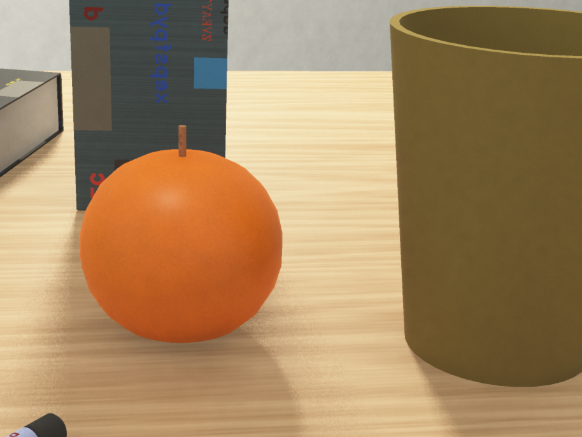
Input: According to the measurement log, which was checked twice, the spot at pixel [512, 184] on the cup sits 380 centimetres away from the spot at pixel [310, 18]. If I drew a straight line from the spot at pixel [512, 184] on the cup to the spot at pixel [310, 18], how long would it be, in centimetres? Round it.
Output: No need to estimate: it's 380 centimetres.
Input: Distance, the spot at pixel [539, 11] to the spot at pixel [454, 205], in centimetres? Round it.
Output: I get 10 centimetres.
